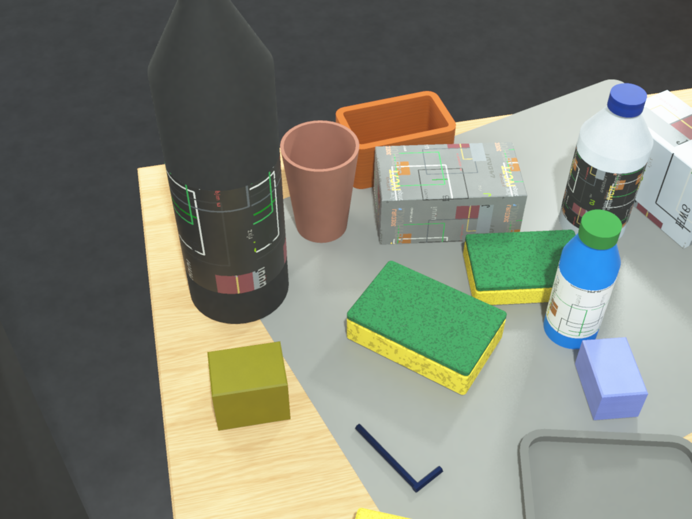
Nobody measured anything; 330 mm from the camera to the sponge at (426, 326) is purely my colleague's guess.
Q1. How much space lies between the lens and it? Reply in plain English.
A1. The sponge at (426, 326) sits about 719 mm away.

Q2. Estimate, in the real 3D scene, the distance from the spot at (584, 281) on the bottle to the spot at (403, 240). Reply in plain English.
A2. 194 mm

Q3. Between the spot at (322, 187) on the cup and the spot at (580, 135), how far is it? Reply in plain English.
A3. Just about 229 mm.

